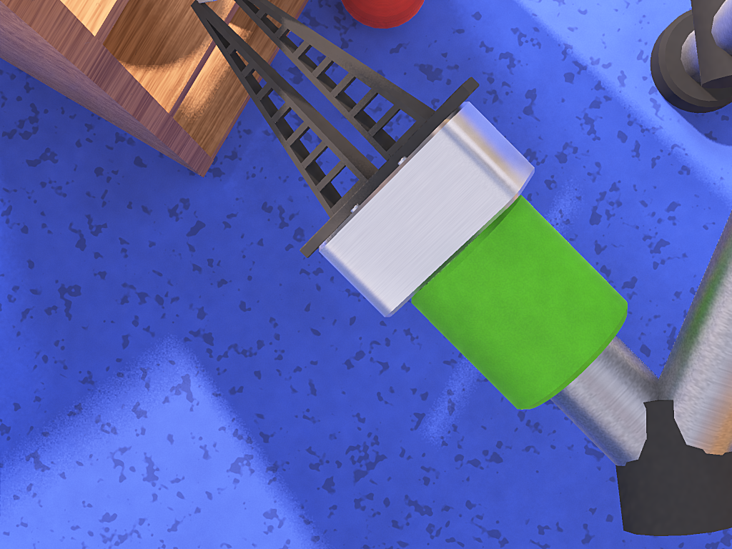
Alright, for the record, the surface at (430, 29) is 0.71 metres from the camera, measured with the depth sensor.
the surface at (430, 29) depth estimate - 0.71 metres
